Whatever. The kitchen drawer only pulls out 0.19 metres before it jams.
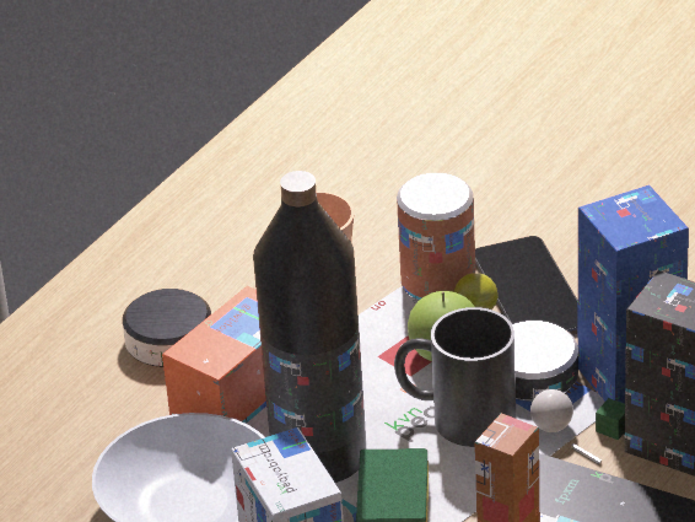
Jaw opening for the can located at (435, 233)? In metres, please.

0.07 metres

